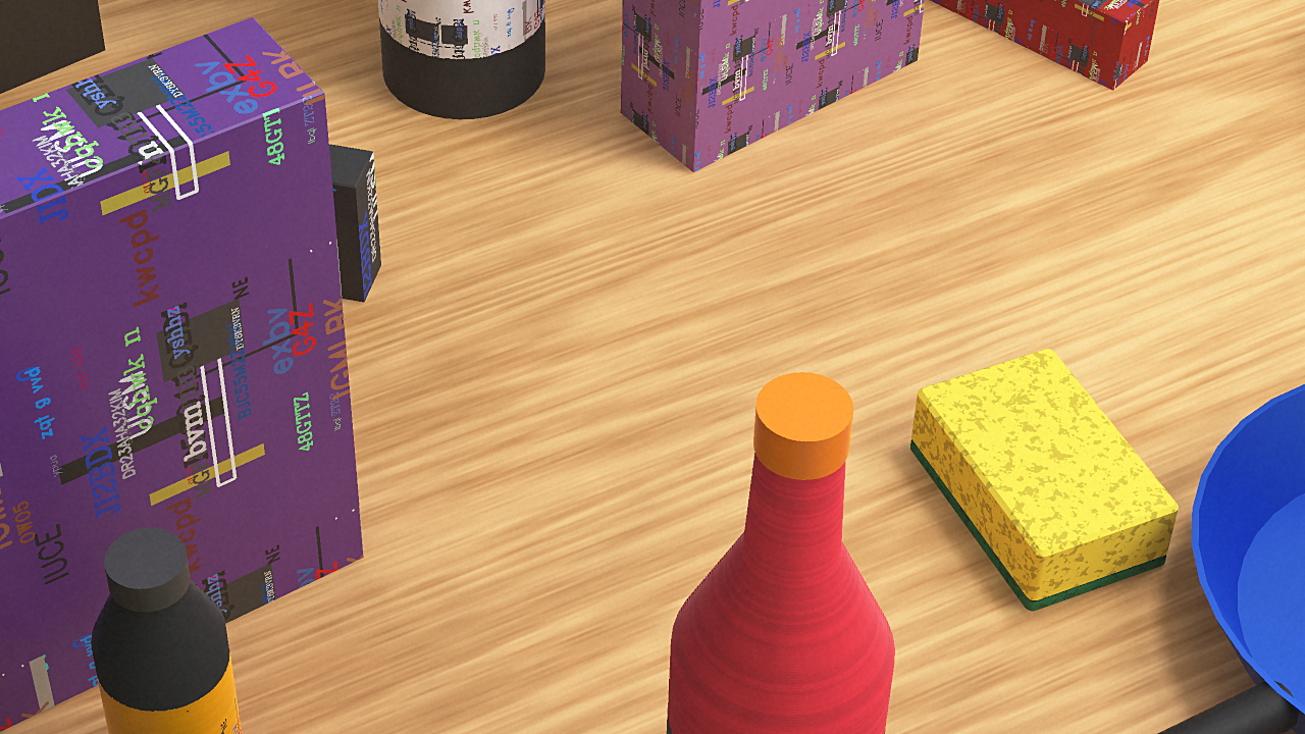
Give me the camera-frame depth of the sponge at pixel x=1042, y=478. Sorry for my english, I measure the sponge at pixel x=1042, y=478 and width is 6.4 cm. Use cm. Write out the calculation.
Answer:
Actual size ≈ 6.4 cm (your figure)
Opposite edges: (968, 529), (1113, 425)
Apparent size = √((1113 - 968)² + (529 - 425)²) = 178 px
Focal length ≈ 2570 px
Distance from the camera = focal length · actual size / apparent size = 2570 · 6.4 / 178 = 92.4 cm
